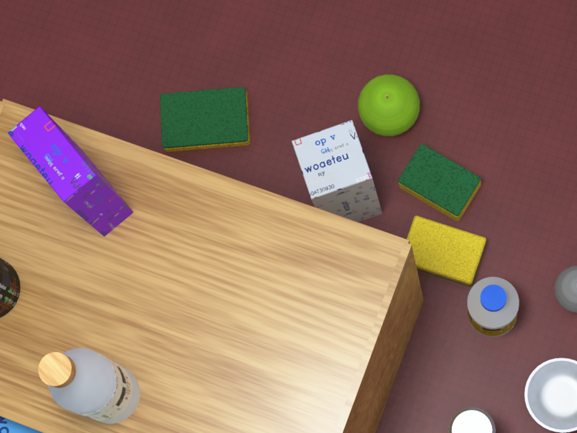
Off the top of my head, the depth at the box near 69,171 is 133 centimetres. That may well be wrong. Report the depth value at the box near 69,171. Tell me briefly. About 157 centimetres.
